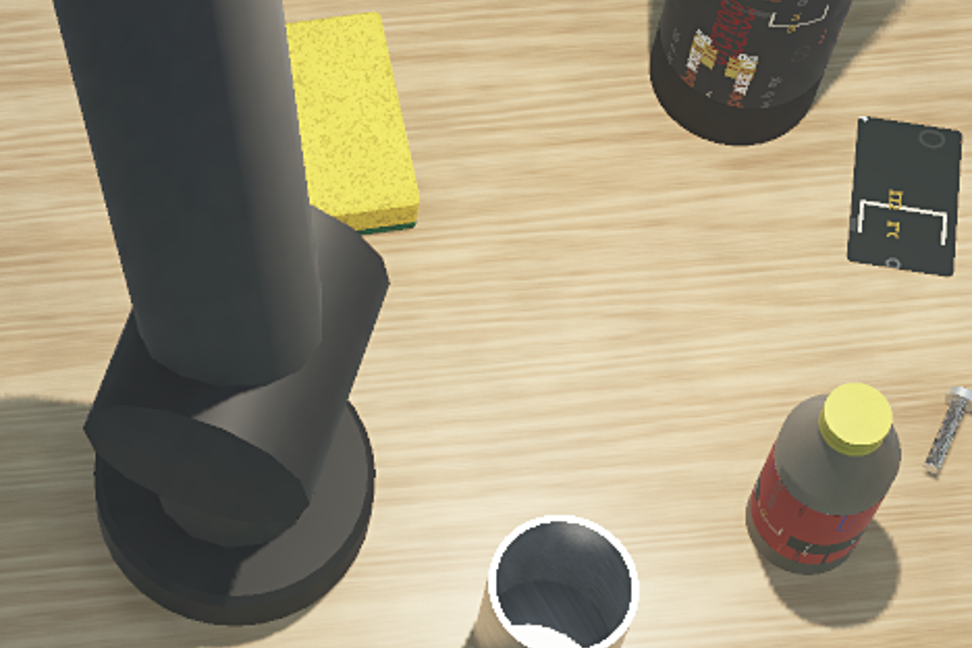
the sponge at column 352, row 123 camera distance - 1.45 meters
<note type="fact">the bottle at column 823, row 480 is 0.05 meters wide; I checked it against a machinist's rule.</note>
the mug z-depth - 1.27 meters
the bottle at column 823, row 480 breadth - 0.05 meters
